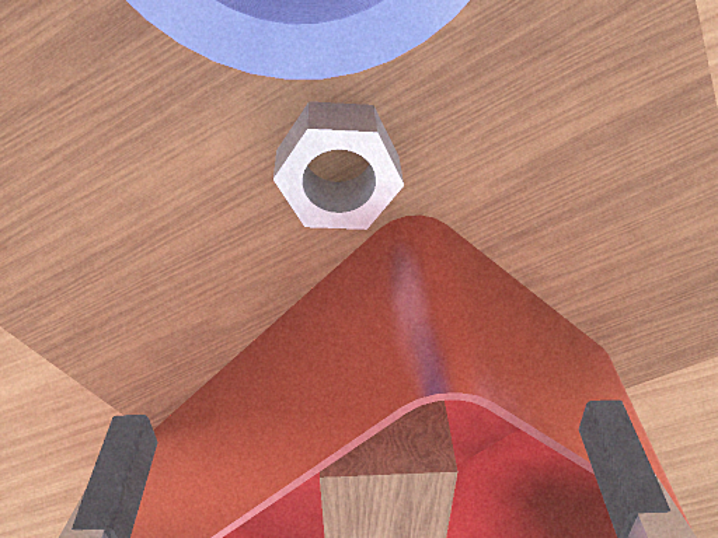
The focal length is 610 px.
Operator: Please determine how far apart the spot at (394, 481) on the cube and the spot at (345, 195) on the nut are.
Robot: Around 0.121m
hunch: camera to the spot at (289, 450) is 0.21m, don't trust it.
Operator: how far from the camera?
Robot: Around 0.212m
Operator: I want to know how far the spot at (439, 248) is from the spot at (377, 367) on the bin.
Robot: Around 0.055m
